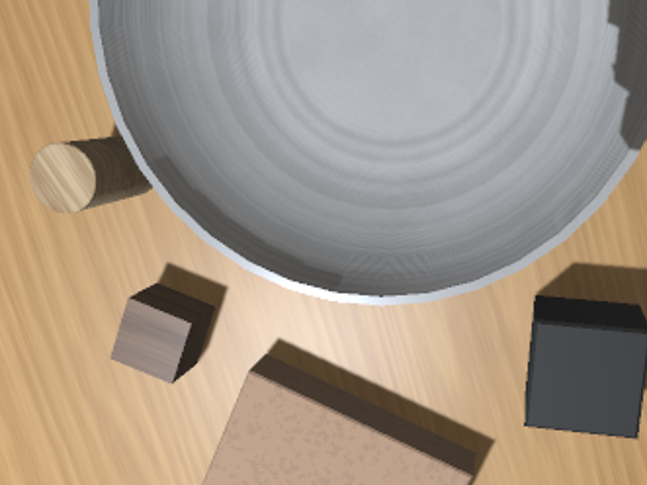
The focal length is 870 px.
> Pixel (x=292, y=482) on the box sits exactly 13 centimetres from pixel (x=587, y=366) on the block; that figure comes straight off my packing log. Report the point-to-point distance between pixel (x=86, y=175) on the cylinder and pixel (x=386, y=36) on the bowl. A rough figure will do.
Straight-line distance, pixel (x=86, y=175) on the cylinder to pixel (x=386, y=36) on the bowl: 12 centimetres.
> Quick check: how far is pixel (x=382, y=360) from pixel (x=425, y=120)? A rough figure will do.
The 3D distance between pixel (x=382, y=360) and pixel (x=425, y=120) comes to 10 centimetres.
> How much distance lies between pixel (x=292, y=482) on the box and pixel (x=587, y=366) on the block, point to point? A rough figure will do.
The vector from pixel (x=292, y=482) on the box to pixel (x=587, y=366) on the block has a length of 13 centimetres.
